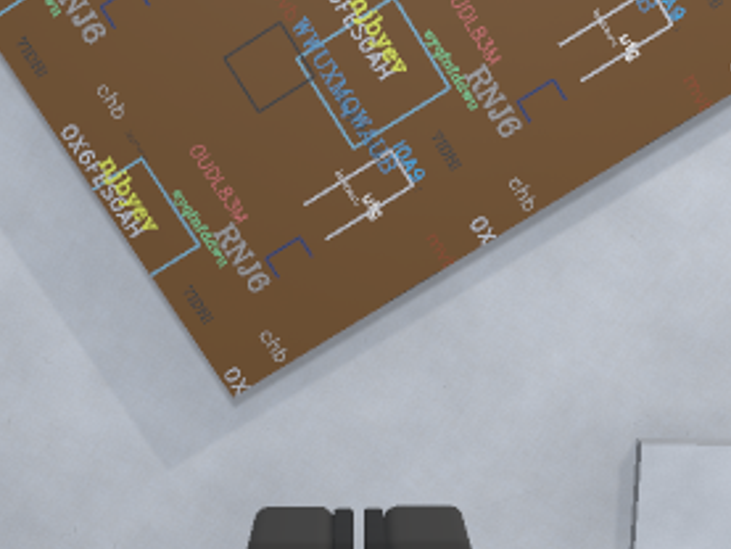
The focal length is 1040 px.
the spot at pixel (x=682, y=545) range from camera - 389 millimetres
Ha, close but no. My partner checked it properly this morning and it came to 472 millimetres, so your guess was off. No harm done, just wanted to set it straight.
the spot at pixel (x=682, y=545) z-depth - 472 millimetres
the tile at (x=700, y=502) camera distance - 468 millimetres
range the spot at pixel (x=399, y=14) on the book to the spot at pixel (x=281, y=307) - 128 millimetres
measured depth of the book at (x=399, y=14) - 402 millimetres
